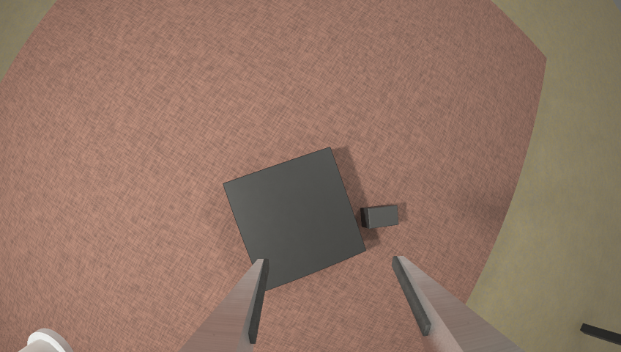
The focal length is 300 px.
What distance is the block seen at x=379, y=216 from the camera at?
I'd say 35.1 cm.
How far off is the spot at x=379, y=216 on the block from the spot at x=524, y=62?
Around 45.3 cm.
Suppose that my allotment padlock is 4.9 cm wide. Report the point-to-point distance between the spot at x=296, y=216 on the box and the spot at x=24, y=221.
That's roughly 39.1 cm.
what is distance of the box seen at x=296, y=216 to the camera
Somewhere near 32.2 cm.
